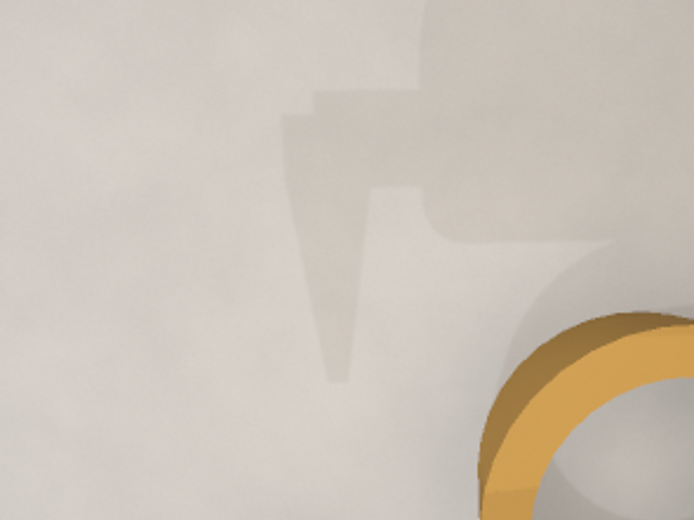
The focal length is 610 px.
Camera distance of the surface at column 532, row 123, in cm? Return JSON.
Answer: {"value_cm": 18.1}
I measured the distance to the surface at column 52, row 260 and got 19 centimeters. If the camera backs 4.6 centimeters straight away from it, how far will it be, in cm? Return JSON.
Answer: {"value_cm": 23.6}
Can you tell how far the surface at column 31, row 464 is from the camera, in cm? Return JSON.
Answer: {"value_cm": 19.1}
